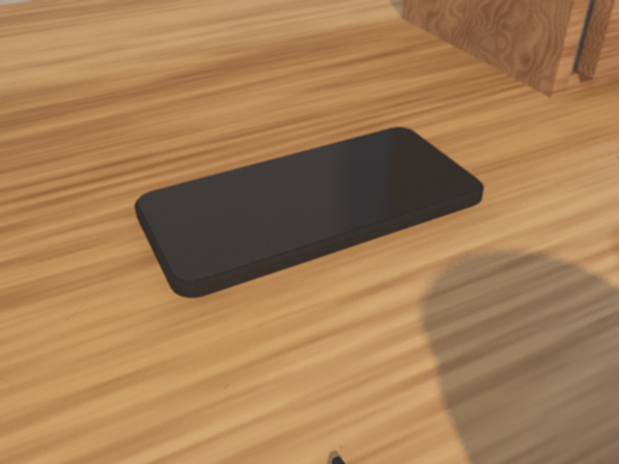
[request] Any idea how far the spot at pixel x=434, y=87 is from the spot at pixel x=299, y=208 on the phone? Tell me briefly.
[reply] Straight line: 6.2 inches.
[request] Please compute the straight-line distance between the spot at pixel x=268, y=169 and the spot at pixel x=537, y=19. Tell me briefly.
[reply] About 7.3 inches apart.
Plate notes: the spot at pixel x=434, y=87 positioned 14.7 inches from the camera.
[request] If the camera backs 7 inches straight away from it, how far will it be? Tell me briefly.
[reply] That comes to 21.7 inches.
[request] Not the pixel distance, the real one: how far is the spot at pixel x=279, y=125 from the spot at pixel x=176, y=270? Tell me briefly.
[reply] It comes to 5.2 inches.
